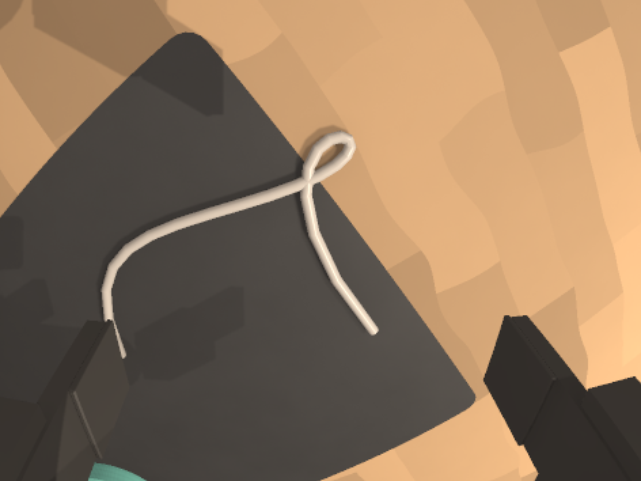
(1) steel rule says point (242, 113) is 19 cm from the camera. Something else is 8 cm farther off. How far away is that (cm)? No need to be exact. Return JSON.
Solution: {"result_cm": 27}
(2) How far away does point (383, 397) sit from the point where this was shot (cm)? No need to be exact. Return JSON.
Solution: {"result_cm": 28}
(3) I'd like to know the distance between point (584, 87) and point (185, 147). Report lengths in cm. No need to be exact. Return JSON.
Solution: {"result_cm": 22}
